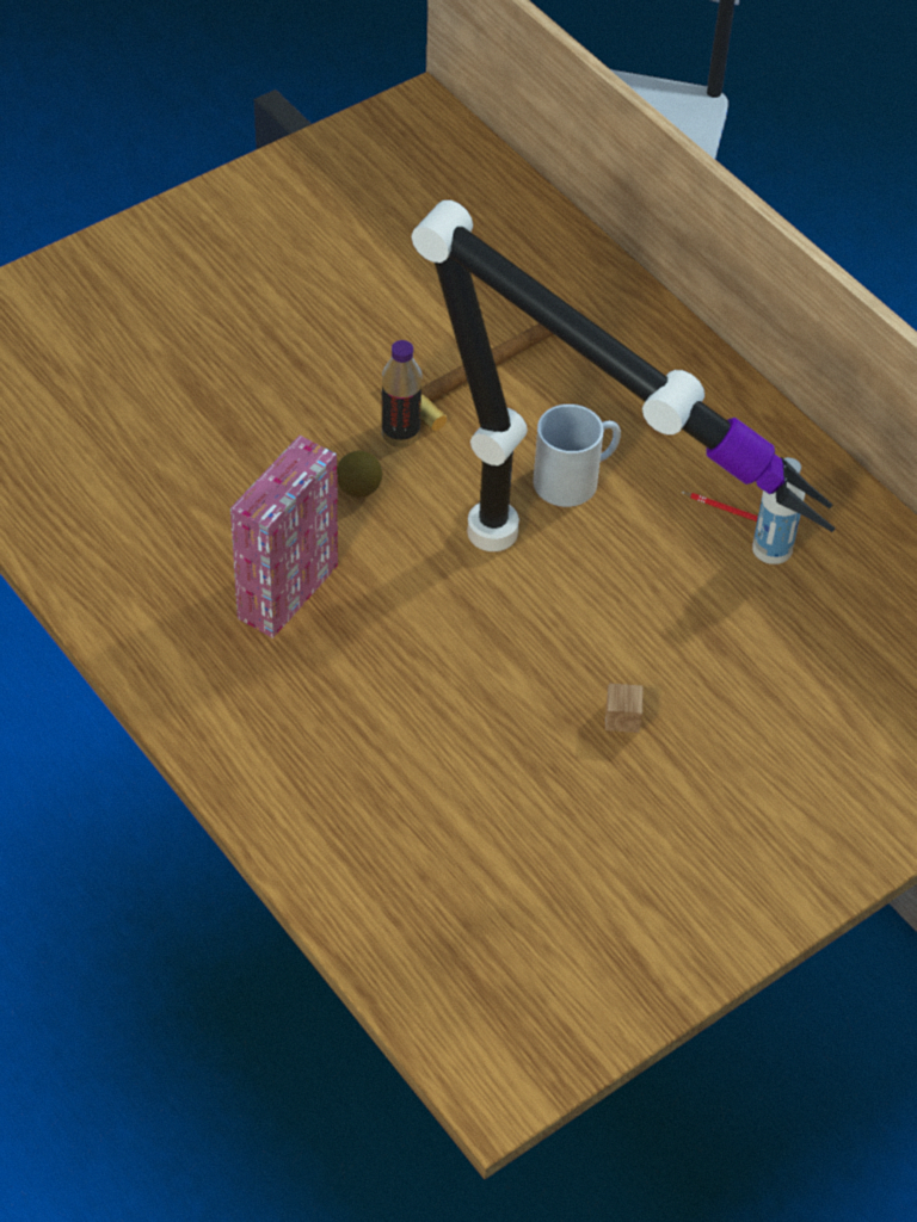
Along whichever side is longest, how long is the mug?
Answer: 0.14m
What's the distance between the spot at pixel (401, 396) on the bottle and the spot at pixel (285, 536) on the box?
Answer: 0.35m
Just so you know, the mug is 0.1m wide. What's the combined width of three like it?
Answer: 0.3m
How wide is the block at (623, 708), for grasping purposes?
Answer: 0.05m
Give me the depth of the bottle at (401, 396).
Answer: 3.49m
